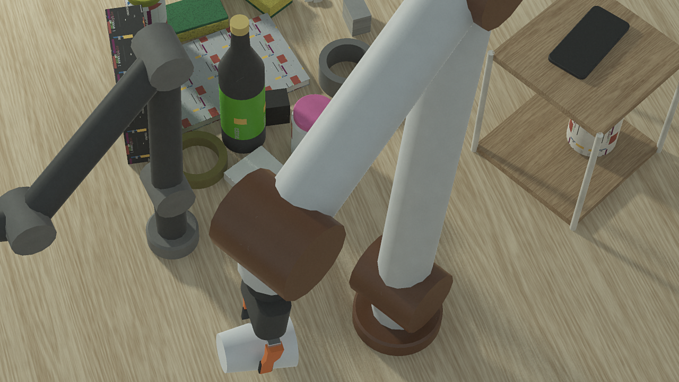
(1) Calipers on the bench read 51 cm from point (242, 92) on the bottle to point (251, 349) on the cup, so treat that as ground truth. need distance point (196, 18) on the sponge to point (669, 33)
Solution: I get 72 cm.
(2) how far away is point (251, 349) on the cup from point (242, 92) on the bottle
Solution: 51 cm, going by the figure you gave.
